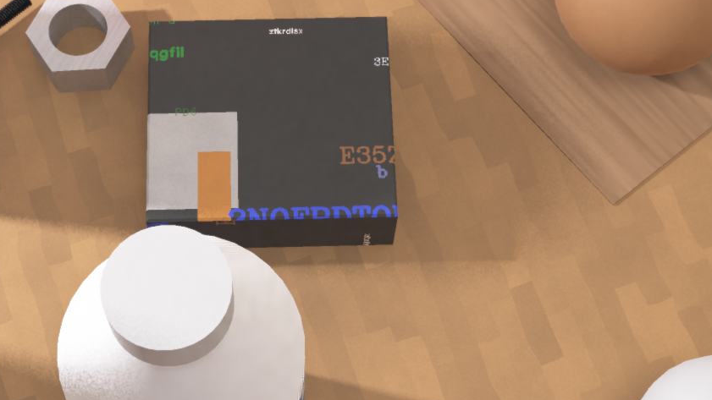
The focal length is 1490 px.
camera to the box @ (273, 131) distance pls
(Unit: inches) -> 19.6 inches
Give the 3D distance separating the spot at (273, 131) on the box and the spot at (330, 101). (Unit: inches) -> 0.9 inches
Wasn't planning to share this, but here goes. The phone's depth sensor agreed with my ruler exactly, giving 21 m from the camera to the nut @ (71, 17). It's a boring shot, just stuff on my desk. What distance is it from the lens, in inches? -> Roughly 21 inches. The 21 m figure must have the wrong number or unit.
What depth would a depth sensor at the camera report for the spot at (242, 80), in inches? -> 19.9 inches
